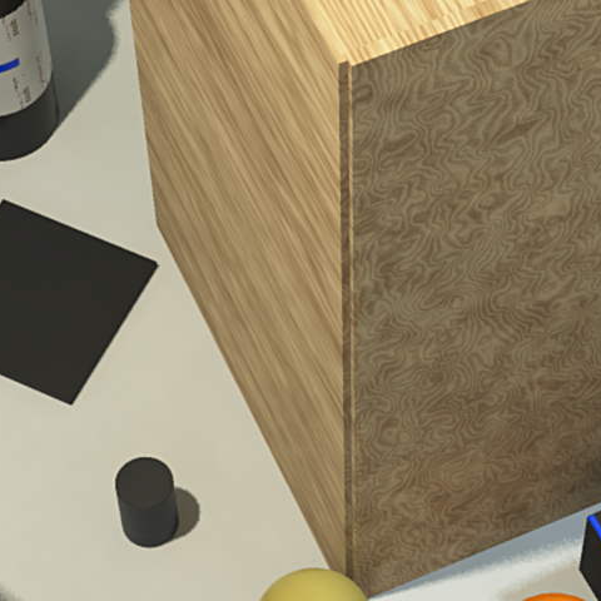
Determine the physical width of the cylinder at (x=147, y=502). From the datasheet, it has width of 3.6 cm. The true width of the cylinder at (x=147, y=502) is 3.6 cm.
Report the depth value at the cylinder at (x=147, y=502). The z-distance from the camera to the cylinder at (x=147, y=502) is 156.8 cm.
